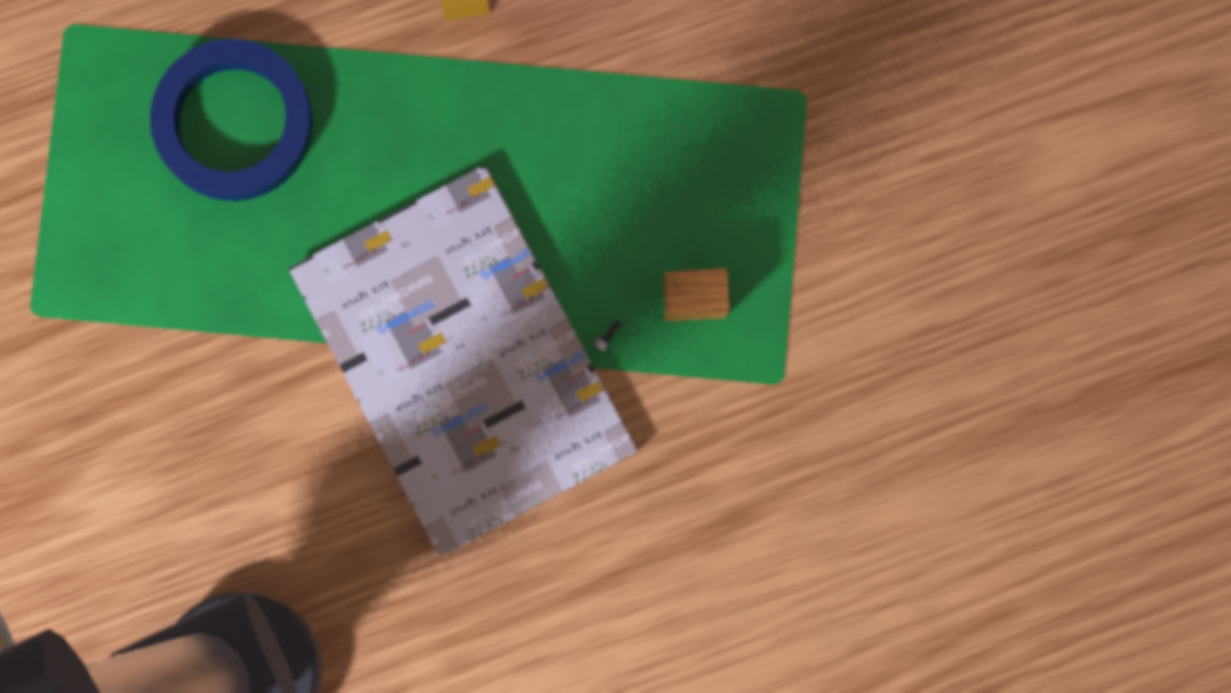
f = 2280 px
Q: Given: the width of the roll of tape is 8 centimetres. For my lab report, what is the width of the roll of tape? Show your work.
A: True size = 8.0 cm (from the question)
There's nothing to calculate: the width is 8.0 cm.
